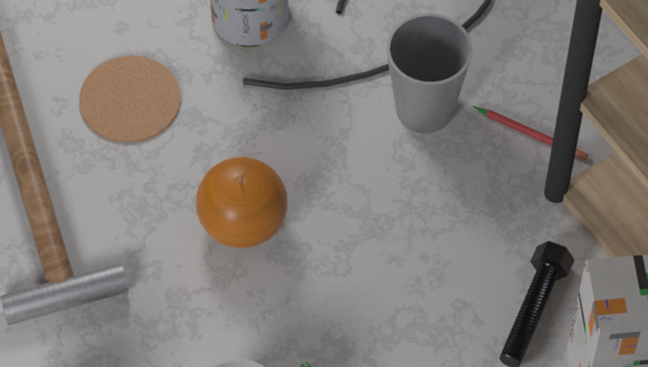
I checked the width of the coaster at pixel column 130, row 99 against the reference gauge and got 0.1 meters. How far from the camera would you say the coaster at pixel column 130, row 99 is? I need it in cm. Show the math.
True size ≈ 10.0 cm (as stated)
Endpoints: (79, 99), (179, 99)
Size in the image = 179 - 79 = 100 px
Focal length ≈ 2330 px
Depth = focal length × true size / size in the image = 2330 × 10.0 / 100 = 233.0 cm
